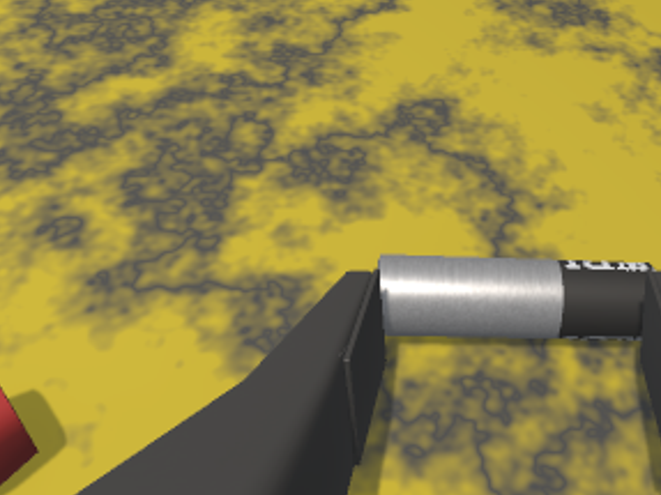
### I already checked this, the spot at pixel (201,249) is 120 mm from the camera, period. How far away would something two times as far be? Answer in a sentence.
That would be 240 mm.

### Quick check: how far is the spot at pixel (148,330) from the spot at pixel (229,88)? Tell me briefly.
53 mm

